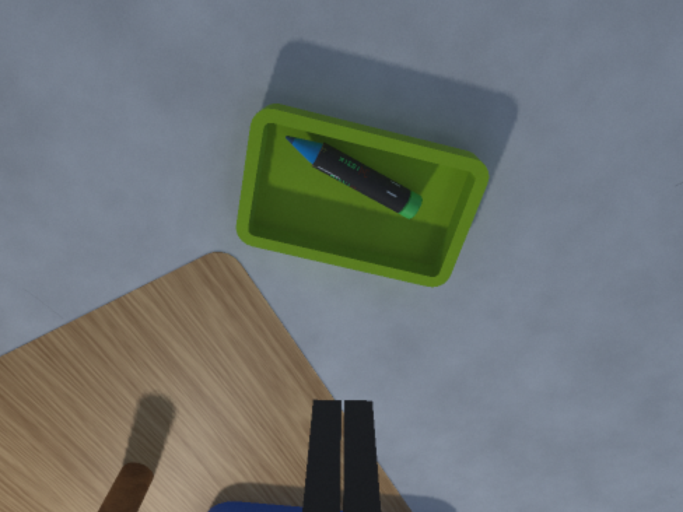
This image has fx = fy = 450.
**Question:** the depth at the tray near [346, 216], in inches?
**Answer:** ~11.2 inches

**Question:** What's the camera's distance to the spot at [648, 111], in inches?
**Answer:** ~9.9 inches

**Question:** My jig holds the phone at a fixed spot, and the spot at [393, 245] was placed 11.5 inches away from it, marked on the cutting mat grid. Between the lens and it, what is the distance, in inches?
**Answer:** 11.5 inches

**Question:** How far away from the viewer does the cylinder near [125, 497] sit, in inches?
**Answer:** ~14.6 inches

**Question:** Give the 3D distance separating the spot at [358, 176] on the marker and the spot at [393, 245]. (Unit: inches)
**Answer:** ~2.3 inches

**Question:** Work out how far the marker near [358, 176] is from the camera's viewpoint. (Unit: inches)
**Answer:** ~10.1 inches

